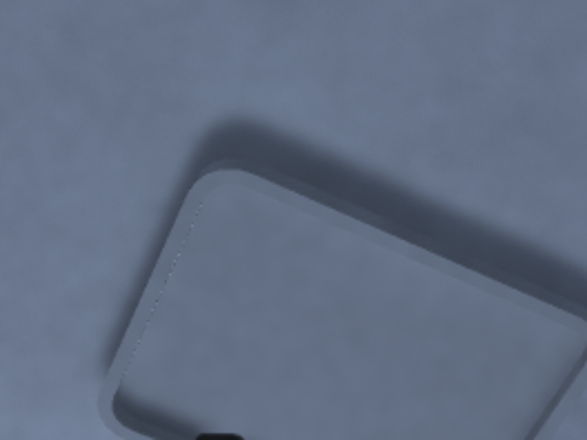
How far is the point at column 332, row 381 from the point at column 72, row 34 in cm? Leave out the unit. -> 18
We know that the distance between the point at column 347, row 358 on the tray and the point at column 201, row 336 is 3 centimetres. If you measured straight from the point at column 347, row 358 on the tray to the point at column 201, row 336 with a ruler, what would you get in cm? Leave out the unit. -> 3
